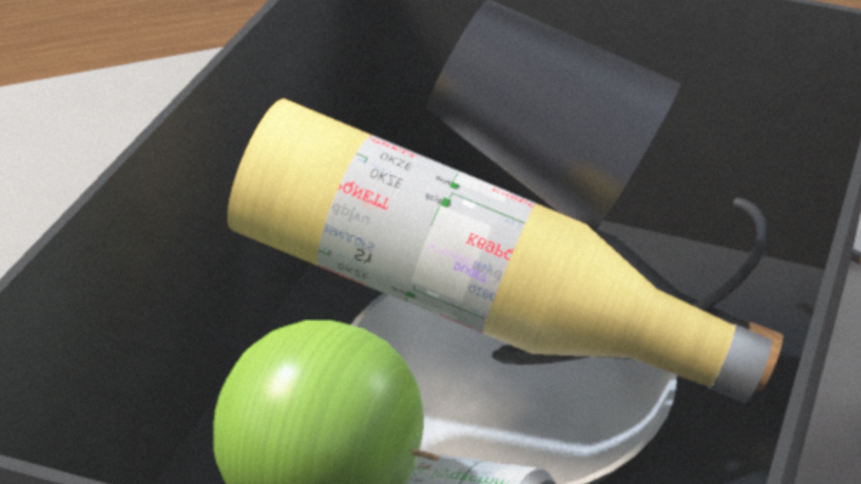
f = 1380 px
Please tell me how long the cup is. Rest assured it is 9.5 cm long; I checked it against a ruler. 9.5 cm
